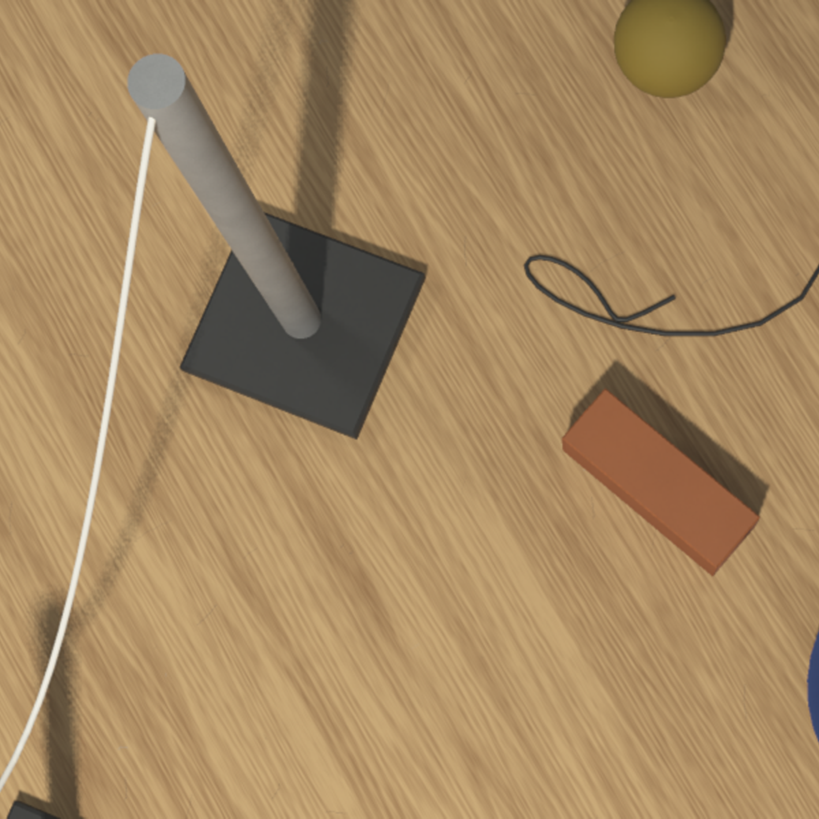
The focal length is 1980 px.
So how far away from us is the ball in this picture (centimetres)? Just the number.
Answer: 114.5
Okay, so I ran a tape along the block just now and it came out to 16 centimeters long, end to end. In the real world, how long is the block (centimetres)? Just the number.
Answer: 16
